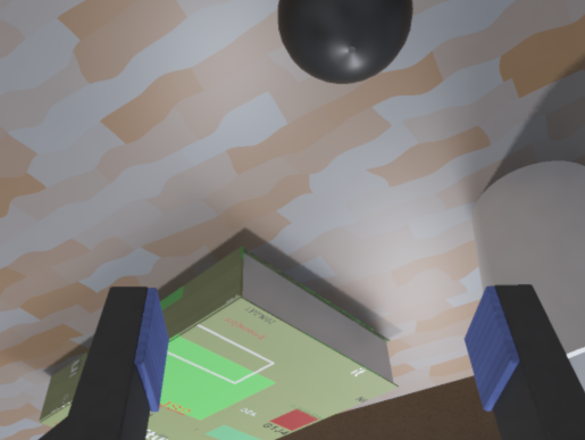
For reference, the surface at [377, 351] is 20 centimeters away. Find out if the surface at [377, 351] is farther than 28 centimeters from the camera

no

